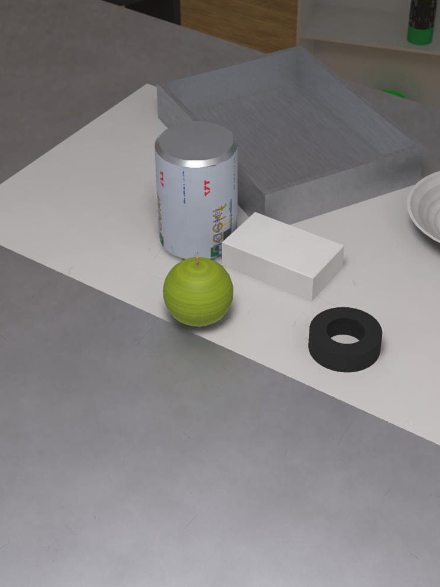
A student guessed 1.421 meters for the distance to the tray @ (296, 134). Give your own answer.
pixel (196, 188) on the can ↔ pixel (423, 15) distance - 1.749 meters
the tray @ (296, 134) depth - 1.184 meters
